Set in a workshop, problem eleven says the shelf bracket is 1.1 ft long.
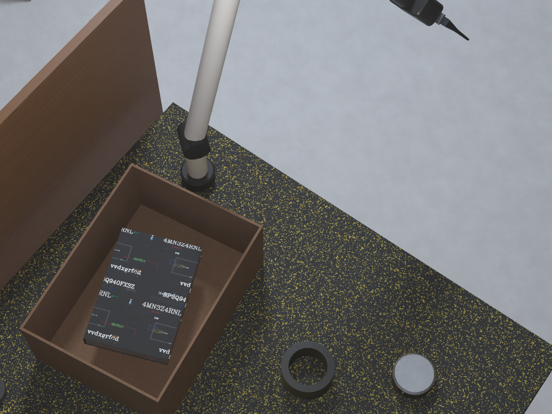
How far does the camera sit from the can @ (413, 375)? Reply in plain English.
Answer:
The scene depth at the can @ (413, 375) is 7 ft.
